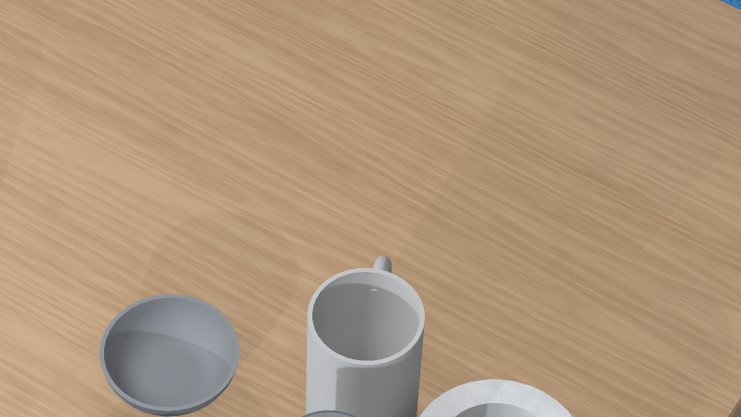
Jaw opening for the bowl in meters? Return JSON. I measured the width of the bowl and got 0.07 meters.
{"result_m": 0.07}
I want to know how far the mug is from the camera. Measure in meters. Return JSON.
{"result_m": 1.31}
